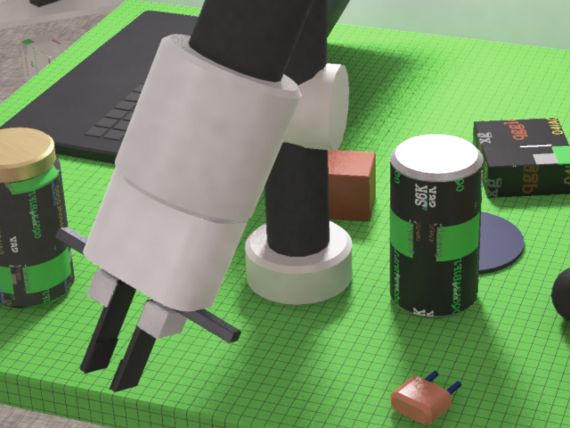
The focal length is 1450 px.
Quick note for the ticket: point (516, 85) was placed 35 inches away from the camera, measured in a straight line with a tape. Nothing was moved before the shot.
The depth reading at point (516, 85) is 35 inches.
